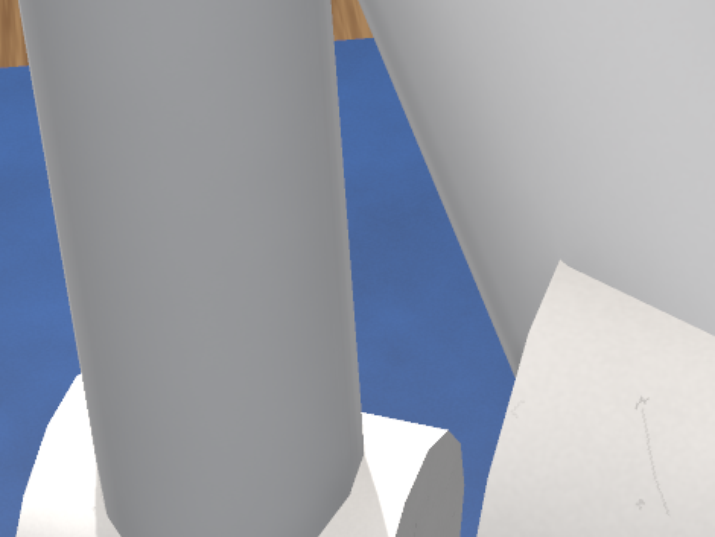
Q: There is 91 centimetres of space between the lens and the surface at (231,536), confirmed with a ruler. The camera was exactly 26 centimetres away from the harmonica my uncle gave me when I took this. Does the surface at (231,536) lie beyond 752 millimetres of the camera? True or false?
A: true
